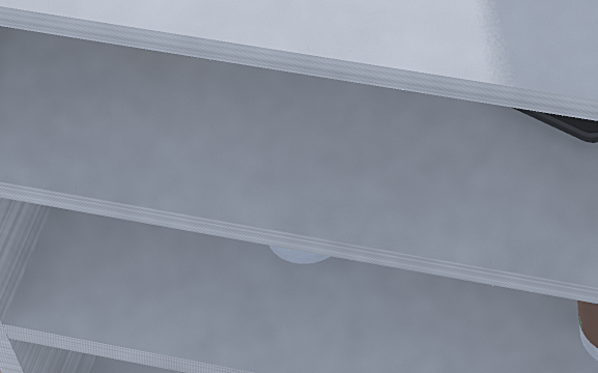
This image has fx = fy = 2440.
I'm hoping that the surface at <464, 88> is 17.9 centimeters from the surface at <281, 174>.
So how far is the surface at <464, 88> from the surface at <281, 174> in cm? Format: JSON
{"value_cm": 20.2}
